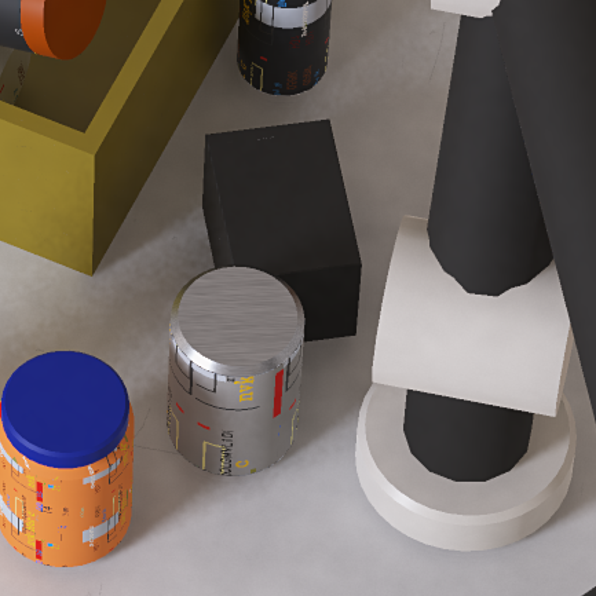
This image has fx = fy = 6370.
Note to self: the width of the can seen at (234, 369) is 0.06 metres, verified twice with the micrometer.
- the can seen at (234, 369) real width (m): 0.06
